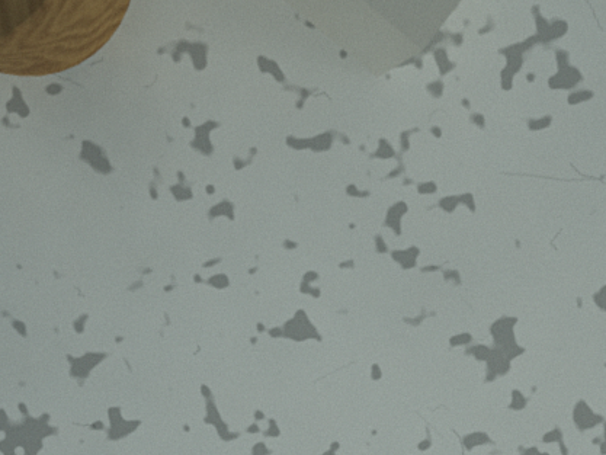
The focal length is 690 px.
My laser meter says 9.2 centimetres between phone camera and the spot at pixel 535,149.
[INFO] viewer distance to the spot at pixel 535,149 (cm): 9.2
